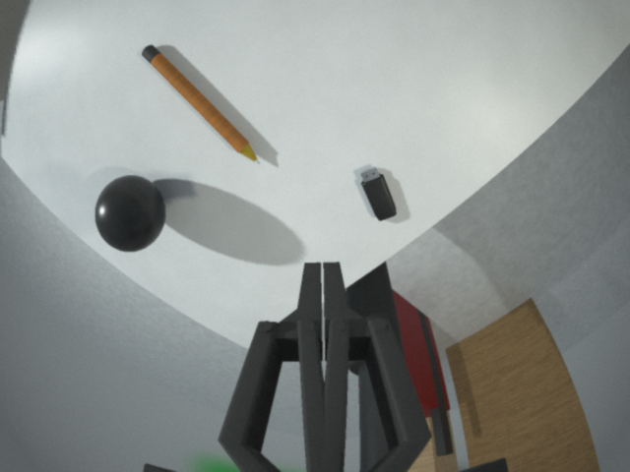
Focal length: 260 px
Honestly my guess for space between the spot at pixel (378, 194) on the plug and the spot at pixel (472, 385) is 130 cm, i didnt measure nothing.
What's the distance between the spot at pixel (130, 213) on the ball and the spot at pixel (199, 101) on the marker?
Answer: About 10.4 cm.
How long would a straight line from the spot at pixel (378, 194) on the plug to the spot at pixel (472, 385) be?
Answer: About 215.9 cm.
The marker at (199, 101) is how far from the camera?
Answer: About 17.1 cm.
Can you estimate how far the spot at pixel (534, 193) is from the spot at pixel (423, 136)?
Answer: About 146.1 cm.
